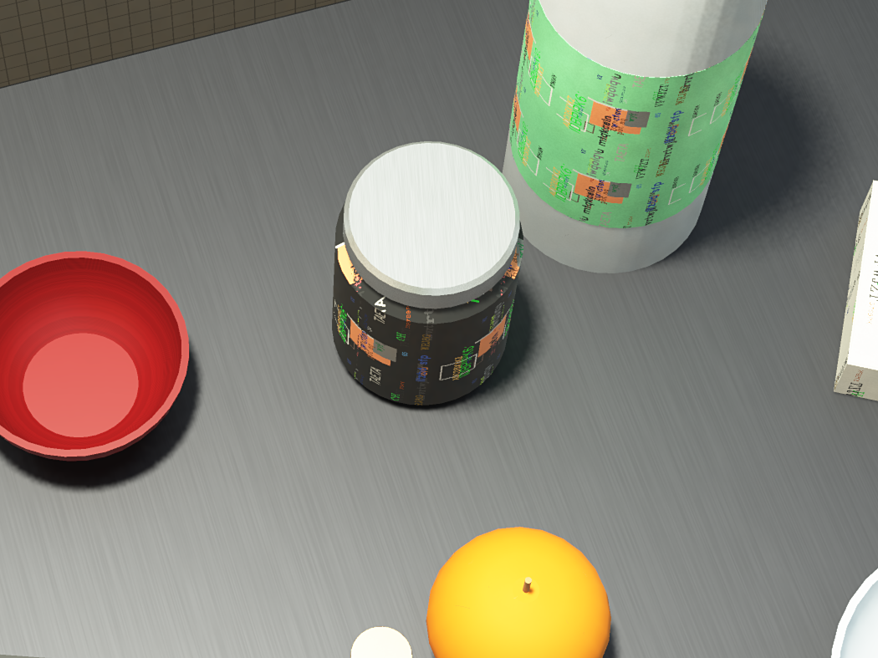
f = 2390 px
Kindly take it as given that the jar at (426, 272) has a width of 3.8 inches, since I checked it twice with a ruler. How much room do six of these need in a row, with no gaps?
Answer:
22.8 inches.
